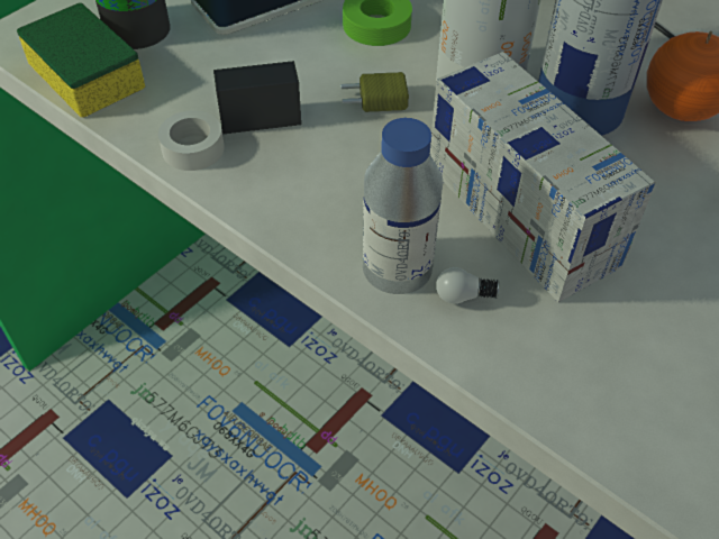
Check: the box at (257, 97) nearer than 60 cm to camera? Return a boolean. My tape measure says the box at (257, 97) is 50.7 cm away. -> true
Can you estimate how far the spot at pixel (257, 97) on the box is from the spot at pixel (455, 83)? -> 12.4 cm
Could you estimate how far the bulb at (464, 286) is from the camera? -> 43.3 cm
